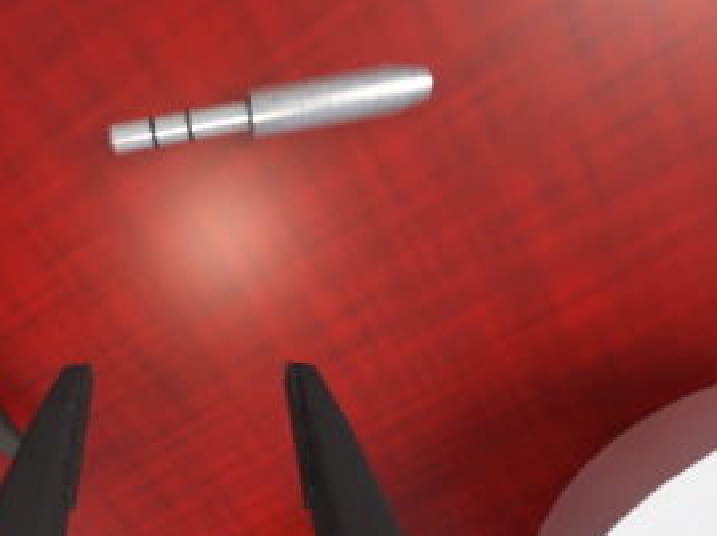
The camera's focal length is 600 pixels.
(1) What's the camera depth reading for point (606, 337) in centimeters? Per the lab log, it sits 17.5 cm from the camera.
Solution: The stated value is 17.5cm.
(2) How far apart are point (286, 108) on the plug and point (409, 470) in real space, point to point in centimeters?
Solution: 10.5cm
